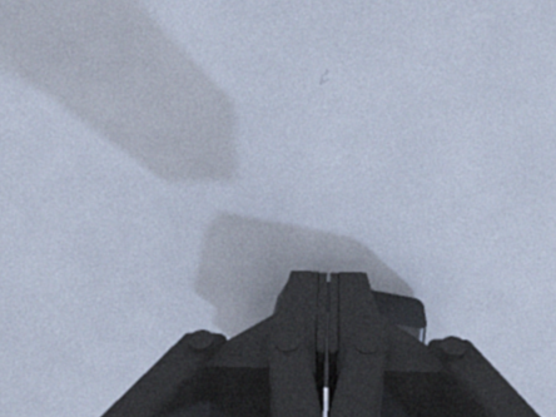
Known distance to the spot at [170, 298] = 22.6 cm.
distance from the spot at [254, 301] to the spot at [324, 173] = 5.2 cm
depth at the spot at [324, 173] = 19.6 cm
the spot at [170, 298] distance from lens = 22.6 cm
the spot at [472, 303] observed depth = 22.1 cm
